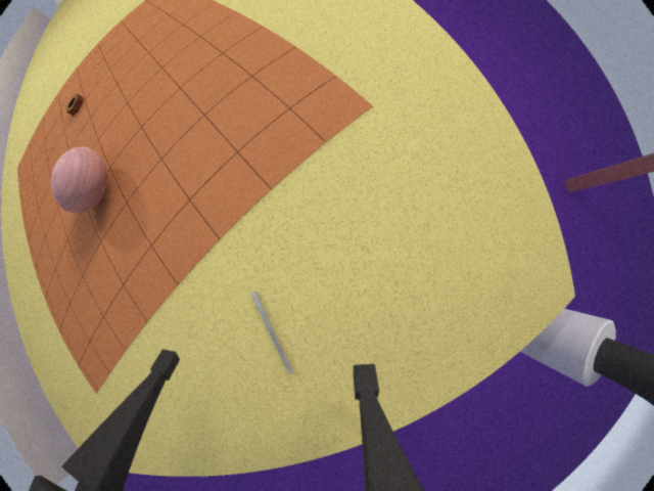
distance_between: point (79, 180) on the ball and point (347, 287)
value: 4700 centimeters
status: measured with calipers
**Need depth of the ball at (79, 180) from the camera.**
12.7 centimeters

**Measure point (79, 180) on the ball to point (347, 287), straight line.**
That 4700 centimeters doesn't fit this picture. I'd estimate 24.1 centimeters.

